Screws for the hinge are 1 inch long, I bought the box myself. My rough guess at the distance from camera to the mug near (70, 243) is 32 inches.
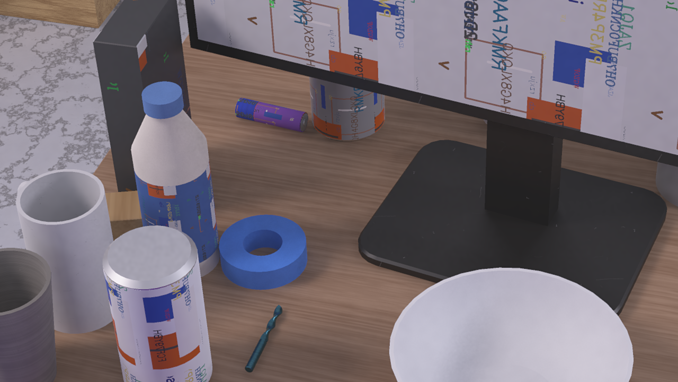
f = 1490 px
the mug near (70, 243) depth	43 inches.
